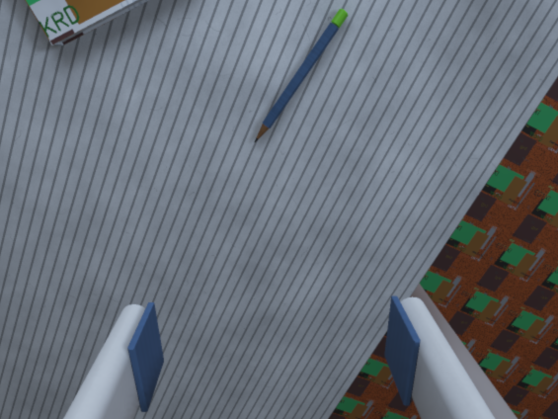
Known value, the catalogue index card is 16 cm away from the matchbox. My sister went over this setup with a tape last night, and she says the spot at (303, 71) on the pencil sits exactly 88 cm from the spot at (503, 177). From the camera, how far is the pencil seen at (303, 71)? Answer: 25.3 cm
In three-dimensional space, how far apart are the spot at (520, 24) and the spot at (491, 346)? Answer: 112.2 cm
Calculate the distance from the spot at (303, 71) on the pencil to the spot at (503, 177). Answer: 88 cm
